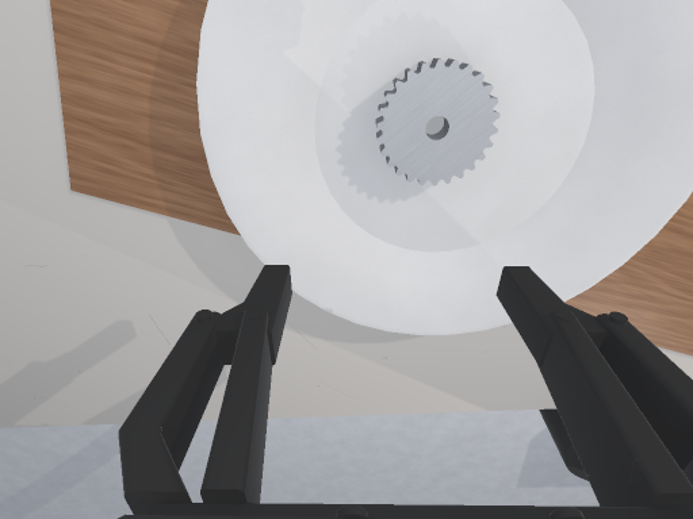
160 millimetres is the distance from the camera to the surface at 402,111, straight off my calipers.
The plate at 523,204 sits 194 millimetres from the camera.
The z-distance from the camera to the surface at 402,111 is 160 millimetres.
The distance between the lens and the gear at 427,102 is 158 millimetres.
